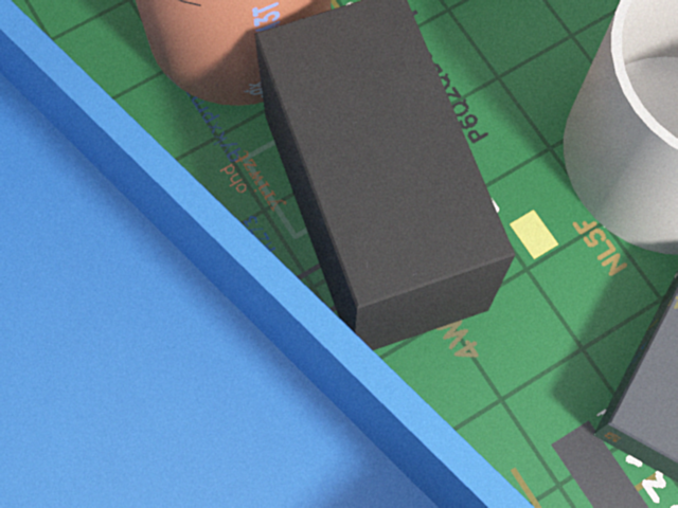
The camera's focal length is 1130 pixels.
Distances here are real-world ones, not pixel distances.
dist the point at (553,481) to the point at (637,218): 95 millimeters.
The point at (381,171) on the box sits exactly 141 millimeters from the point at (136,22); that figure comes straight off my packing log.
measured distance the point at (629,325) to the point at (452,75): 113 millimeters.
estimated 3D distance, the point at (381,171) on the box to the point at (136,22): 141 millimeters.
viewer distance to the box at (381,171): 344 millimeters.
